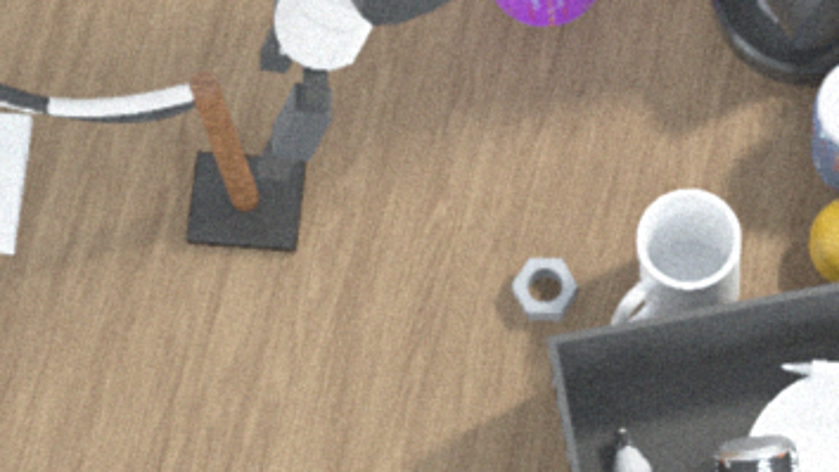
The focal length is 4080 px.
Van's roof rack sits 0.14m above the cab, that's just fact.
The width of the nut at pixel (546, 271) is 0.04m.
